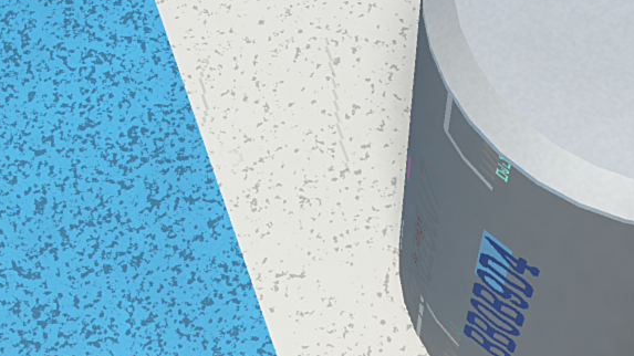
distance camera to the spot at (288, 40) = 0.33 m
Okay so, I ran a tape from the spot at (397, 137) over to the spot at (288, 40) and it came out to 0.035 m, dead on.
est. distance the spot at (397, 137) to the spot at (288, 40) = 0.035 m
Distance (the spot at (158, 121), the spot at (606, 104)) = 0.146 m
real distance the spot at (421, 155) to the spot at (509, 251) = 0.024 m
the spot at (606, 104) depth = 0.197 m
